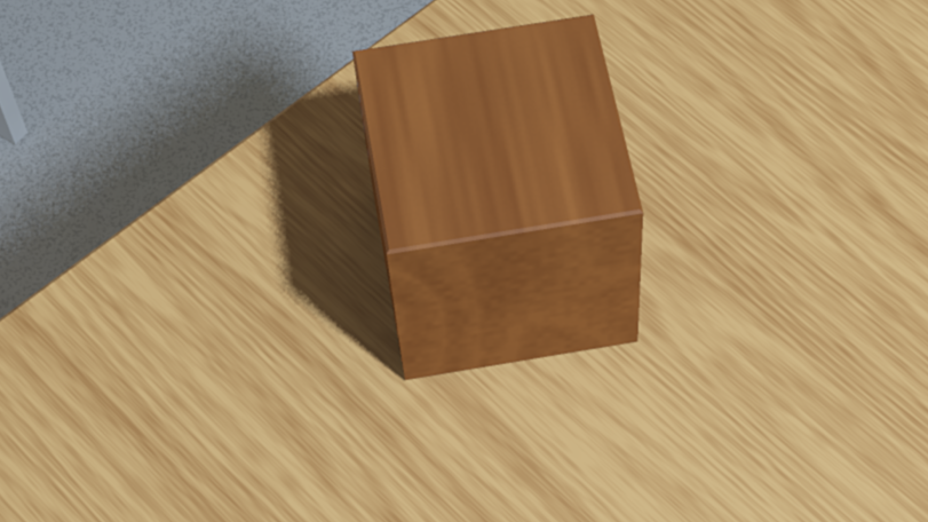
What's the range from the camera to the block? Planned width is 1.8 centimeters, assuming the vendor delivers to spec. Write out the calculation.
Real size ≈ 5.5 cm
Opposite edges: (378, 215), (633, 173)
Size in the image = √((633 - 378)² + (215 - 173)²) = 258 px
Focal length ≈ 2110 px
Depth = focal length × real size / size in the image = 2110 × 5.5 / 258 = 45.0 cm
